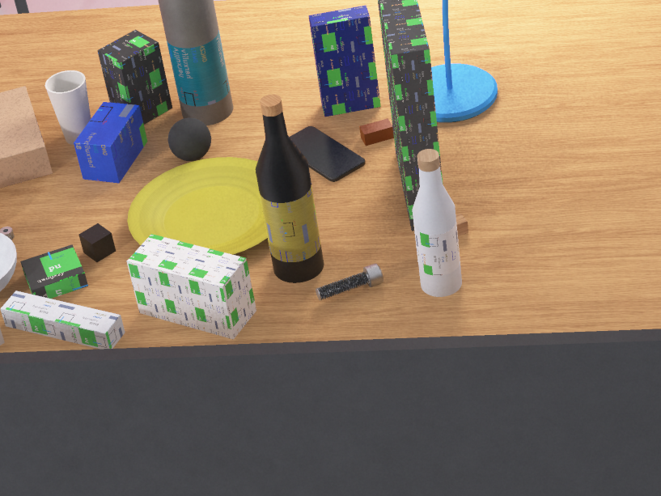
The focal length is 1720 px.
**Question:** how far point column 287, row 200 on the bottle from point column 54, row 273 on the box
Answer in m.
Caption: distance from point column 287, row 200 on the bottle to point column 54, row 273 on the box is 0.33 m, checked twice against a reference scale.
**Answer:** It's 0.33 m, as stated.

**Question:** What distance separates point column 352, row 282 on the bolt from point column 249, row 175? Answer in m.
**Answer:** I get 0.28 m.

